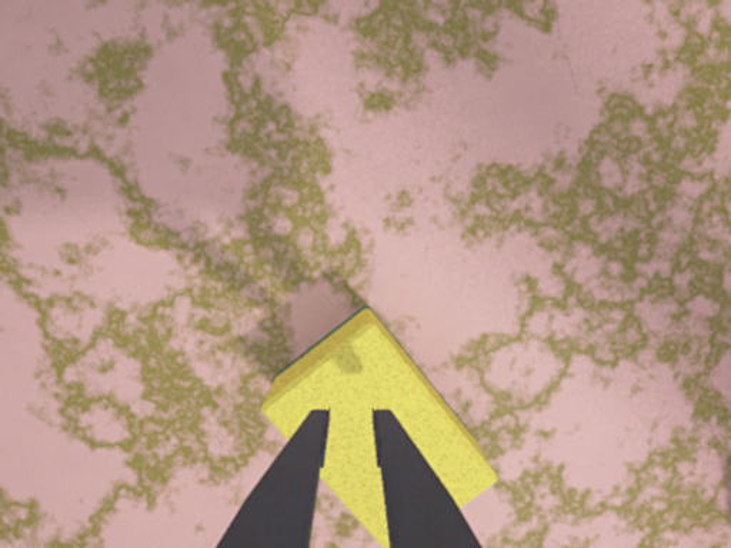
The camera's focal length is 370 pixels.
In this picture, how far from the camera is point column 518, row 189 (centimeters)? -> 17.9
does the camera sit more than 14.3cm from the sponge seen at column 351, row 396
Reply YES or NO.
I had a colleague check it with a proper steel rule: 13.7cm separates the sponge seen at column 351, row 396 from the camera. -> NO
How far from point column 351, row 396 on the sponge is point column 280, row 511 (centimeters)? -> 6.6
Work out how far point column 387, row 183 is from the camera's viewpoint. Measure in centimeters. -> 16.2
